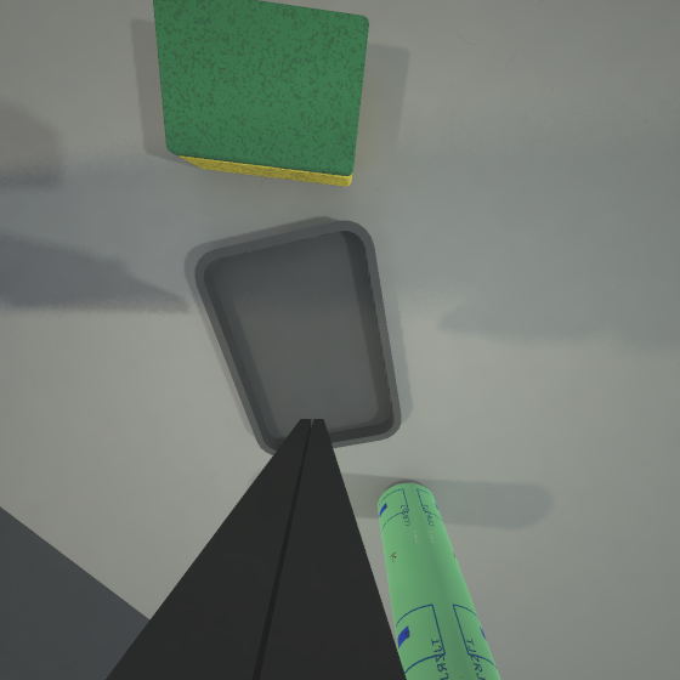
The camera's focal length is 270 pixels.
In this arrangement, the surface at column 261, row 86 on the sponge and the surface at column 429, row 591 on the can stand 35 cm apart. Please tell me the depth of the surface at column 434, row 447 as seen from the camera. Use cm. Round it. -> 28 cm
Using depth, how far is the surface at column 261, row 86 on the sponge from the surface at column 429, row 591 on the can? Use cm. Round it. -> 35 cm
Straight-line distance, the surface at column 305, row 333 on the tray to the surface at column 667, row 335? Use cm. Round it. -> 32 cm
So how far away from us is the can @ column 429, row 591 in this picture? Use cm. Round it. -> 20 cm
